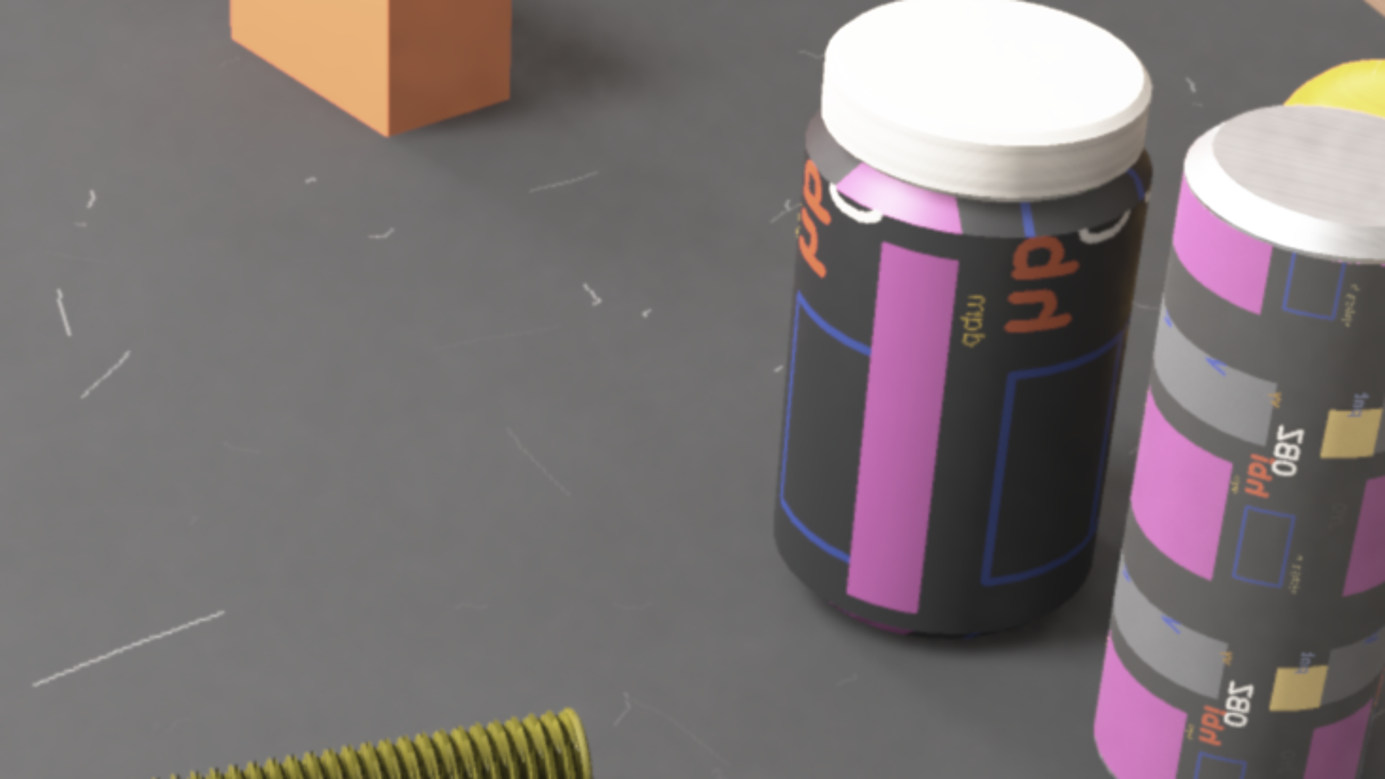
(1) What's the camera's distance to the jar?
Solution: 52.8 centimeters
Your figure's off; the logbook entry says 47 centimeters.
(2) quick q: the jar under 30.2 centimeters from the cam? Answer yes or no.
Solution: no
